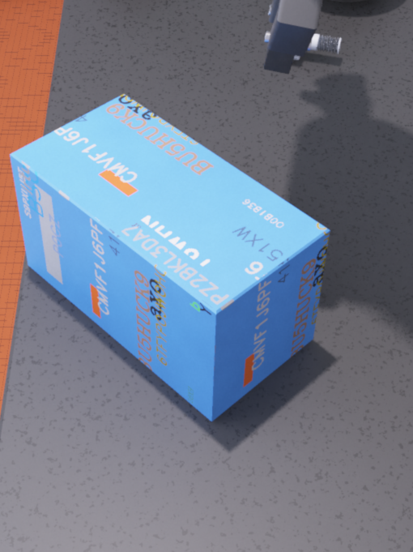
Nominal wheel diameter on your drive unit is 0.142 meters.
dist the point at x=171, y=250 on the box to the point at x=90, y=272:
0.055 meters
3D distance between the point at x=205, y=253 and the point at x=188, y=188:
0.038 meters
